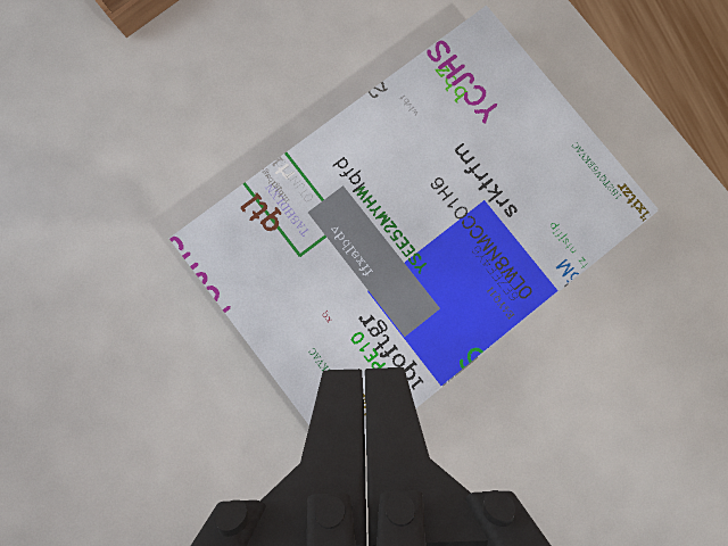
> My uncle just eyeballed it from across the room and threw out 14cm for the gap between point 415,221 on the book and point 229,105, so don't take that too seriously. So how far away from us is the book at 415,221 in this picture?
Roughly 18cm.
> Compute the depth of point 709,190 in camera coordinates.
The depth is 20cm.
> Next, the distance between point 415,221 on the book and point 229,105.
The distance is about 12cm.
